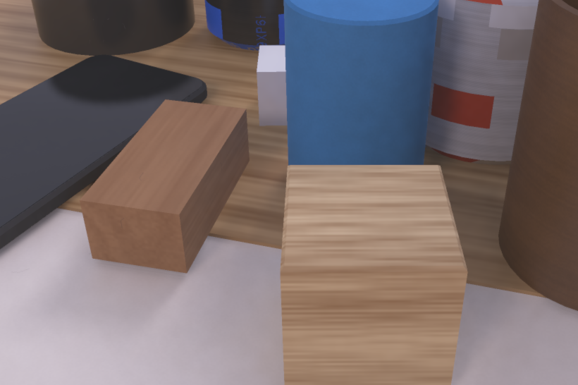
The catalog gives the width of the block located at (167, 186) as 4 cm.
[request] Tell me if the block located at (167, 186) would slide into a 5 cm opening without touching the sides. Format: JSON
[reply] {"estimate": true}
